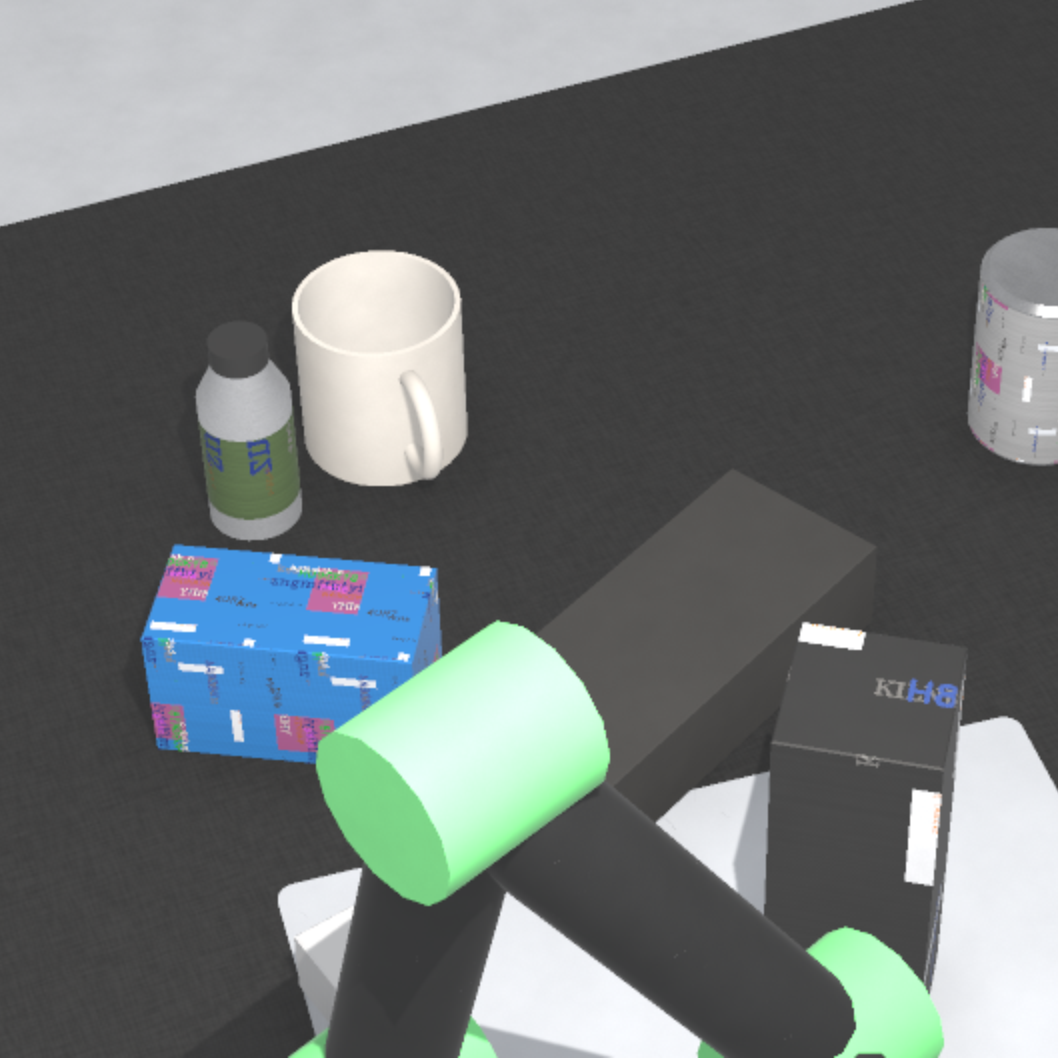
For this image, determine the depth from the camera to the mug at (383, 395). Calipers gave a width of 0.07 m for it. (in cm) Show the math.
Physical size = 7.0 cm, as given
Edges: (299, 372), (463, 363)
Apparent size = √((463 − 299)² + (372 − 363)²) = 164 px
Focal length ≈ 3070 px
Distance = focal length × physical size ÷ apparent size = 3070 × 7.0 ÷ 164 = 131.0 cm
